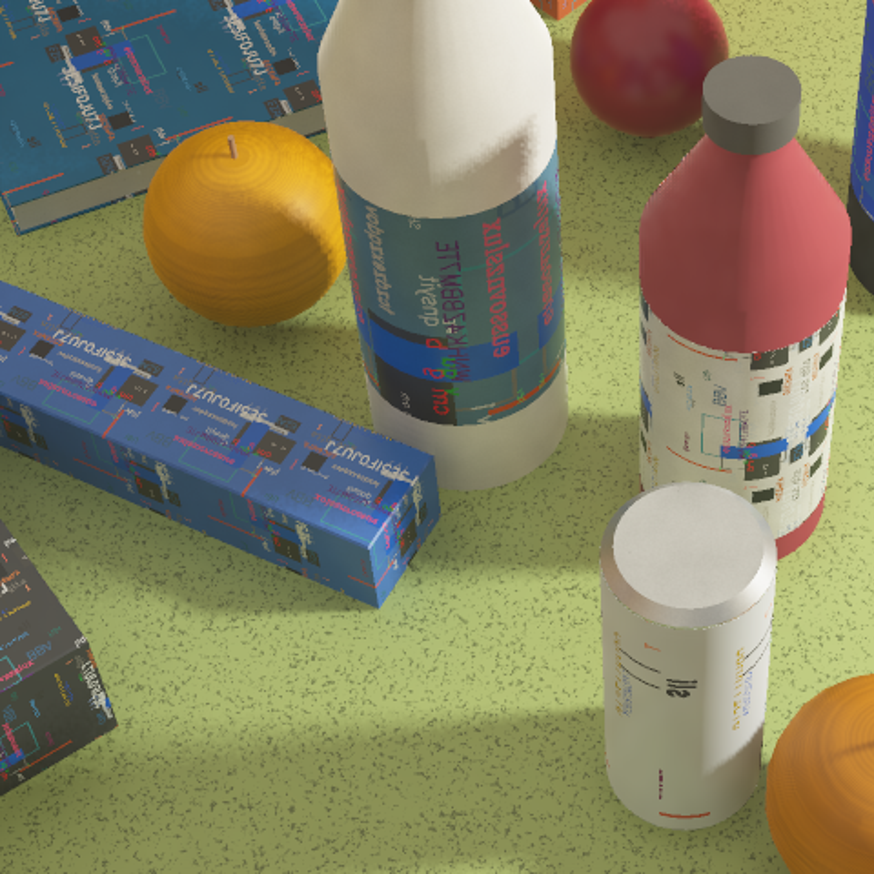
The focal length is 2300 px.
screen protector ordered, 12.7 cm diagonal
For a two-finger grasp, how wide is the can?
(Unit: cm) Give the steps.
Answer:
Distance ≈ 71.0 cm
Opposite edges: (603, 656), (769, 656)
Size in pixels = 769 - 603 = 166 px
Physical size = distance × size in pixels / focal length = 71.0 × 166 / 2300 = 5.1 cm
